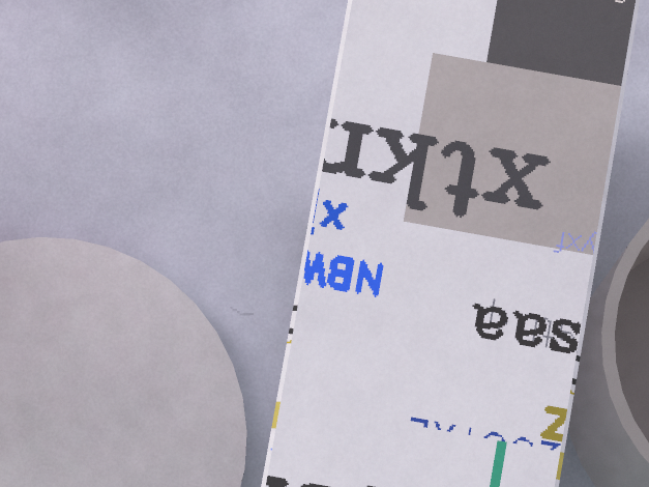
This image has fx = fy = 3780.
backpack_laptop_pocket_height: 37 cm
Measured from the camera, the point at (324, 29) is 98 cm away.
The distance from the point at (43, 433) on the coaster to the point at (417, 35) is 28 cm.
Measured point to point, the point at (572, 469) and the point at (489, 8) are 28 cm apart.
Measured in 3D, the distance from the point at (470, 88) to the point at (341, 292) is 4 cm.
